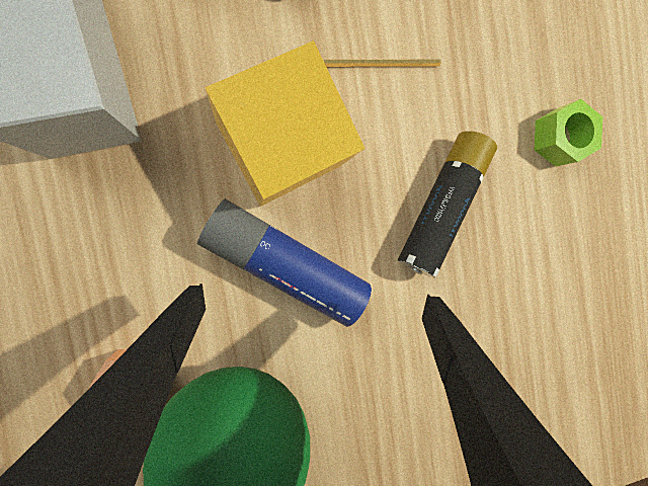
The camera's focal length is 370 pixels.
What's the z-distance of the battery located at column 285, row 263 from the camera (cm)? 14 centimeters
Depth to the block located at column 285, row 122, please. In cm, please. 12 centimeters
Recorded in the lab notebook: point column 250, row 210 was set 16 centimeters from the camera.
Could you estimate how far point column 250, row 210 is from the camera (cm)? 16 centimeters
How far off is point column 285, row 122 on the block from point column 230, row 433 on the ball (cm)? 10 centimeters
